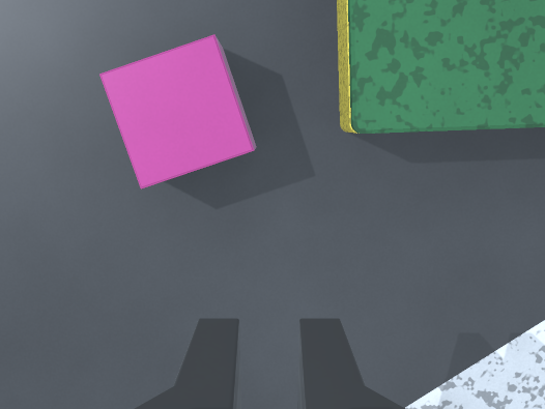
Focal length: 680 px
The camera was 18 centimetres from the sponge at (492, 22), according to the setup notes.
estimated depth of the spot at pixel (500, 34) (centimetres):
18
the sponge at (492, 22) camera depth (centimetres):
18
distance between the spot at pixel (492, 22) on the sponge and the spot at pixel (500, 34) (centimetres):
0.4
